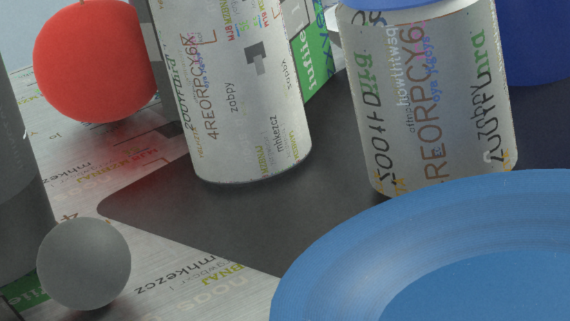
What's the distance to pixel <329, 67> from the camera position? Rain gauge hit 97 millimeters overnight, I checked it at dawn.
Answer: ~790 millimeters
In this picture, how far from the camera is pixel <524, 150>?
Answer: ~636 millimeters
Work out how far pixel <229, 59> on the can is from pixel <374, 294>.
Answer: ~168 millimeters
